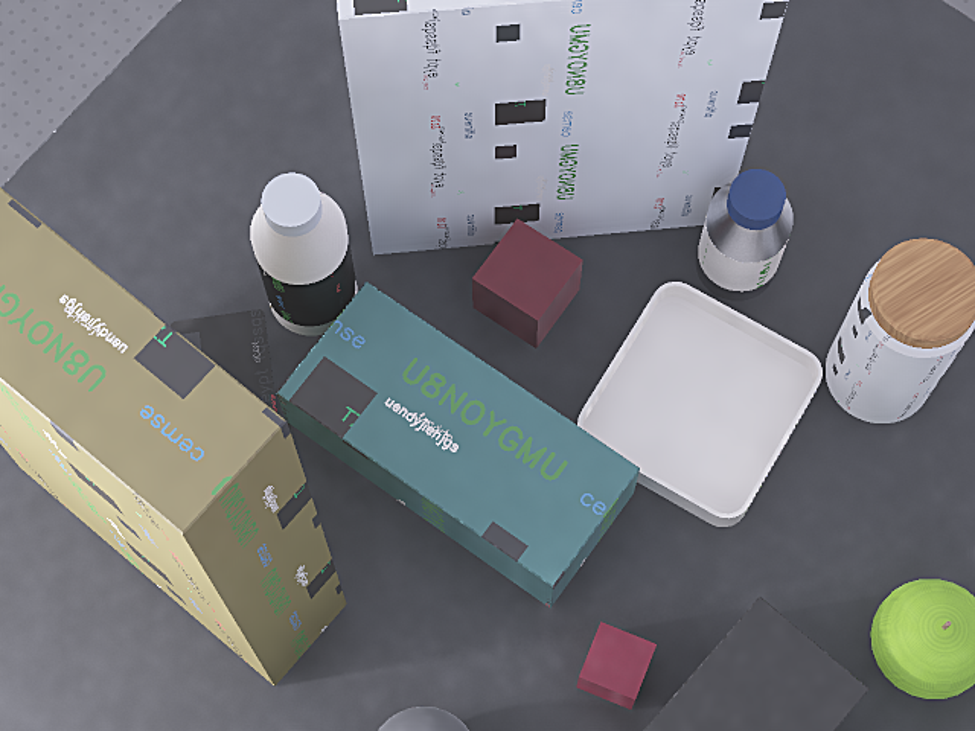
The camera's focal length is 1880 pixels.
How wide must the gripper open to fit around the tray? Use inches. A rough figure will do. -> Looks like 4 inches.
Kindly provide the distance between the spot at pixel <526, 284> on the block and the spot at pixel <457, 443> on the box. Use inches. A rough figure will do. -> Approximately 4 inches.
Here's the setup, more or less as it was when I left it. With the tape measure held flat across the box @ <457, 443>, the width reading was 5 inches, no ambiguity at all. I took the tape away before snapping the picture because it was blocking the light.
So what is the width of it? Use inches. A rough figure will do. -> According to the information above, 5 inches.
